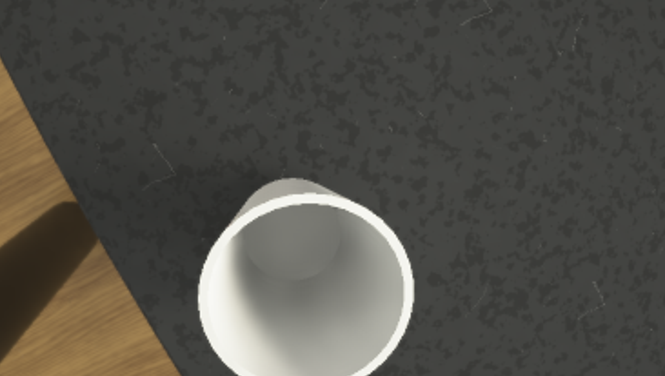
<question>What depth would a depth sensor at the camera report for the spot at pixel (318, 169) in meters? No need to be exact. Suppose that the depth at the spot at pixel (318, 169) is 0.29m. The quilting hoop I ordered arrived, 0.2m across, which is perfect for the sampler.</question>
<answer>0.29m</answer>
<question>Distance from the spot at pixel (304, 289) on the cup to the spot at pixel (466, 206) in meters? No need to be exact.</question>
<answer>~0.08m</answer>
